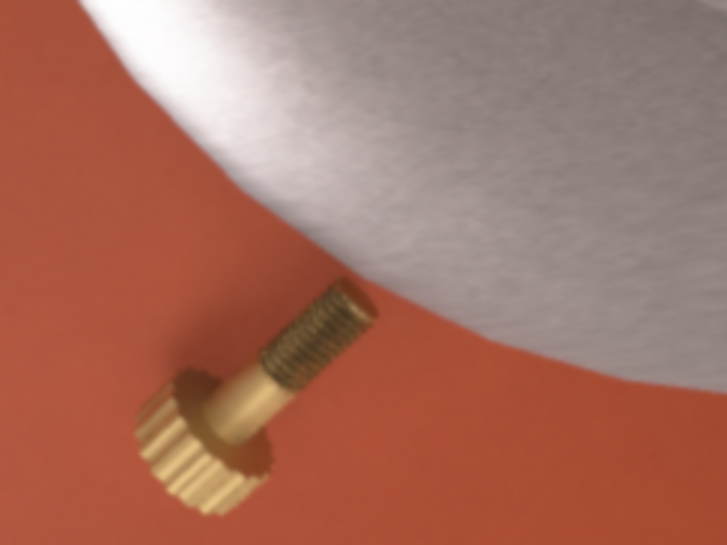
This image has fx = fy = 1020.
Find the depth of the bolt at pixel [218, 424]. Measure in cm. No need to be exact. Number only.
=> 14
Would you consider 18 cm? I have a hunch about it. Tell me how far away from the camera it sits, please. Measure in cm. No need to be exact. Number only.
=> 14
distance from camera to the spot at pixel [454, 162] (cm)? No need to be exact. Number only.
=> 12
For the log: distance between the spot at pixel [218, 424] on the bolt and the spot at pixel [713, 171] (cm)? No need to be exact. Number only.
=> 7
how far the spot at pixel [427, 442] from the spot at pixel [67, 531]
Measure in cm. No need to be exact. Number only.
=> 6
